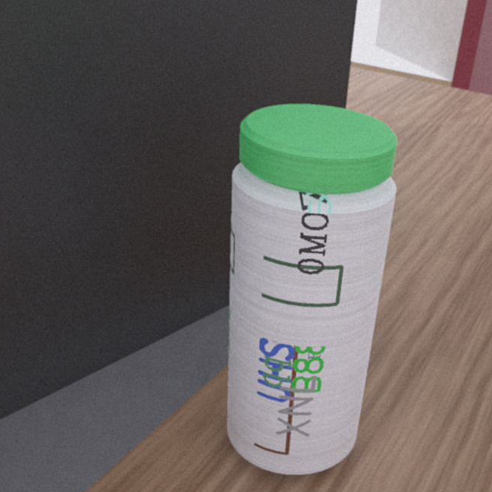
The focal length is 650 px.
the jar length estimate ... 0.15 m
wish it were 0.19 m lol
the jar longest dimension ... 0.15 m
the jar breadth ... 0.06 m
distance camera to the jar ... 0.23 m
